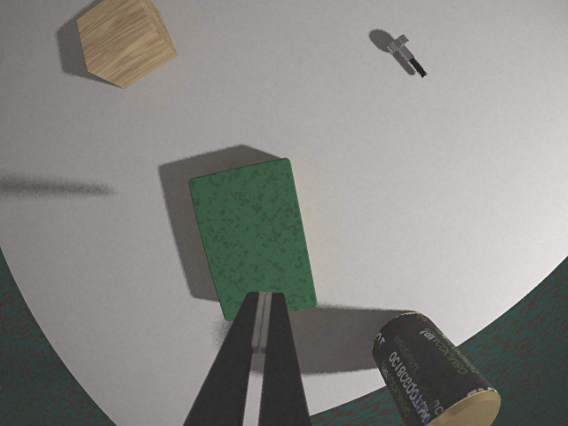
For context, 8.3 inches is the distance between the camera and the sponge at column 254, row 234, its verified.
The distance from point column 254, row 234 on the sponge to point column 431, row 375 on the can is 6.9 inches.
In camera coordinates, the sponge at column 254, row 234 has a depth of 8.3 inches.
